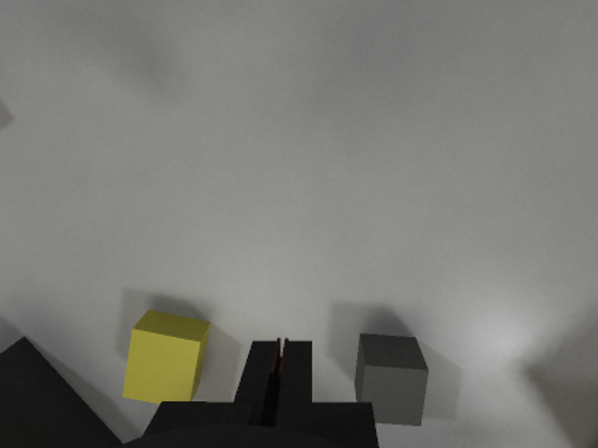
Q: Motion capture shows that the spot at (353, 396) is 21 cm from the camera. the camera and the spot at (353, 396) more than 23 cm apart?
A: No
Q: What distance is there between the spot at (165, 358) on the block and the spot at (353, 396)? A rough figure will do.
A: I get 9 cm.
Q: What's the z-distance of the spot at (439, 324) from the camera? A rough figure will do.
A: The camera is 20 cm from the spot at (439, 324).
